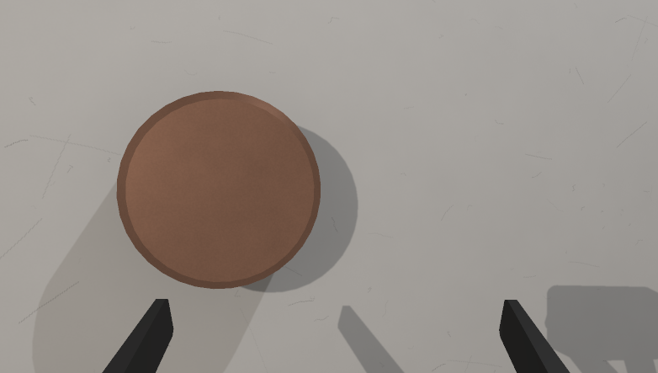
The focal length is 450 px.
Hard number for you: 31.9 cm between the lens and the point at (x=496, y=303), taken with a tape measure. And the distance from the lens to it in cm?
31.9 cm.
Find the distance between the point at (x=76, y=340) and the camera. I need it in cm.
25.1 cm.
